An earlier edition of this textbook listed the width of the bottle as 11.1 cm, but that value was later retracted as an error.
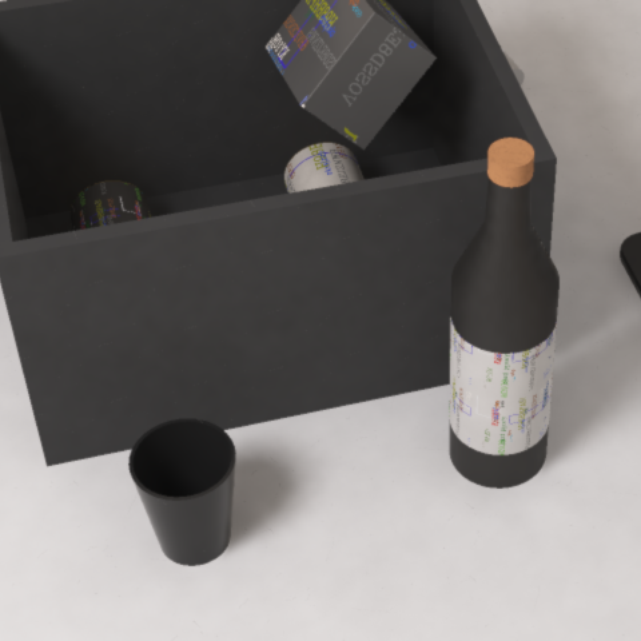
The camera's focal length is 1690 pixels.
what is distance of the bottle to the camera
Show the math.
Real size ≈ 7.3 cm
Edge pixels: (452, 311), (556, 314)
Size in pixels = √((556 - 452)² + (314 - 311)²) = 104 px
Distance = focal length × real size / size in pixels = 1690 × 7.3 / 104 = 118.6 cm
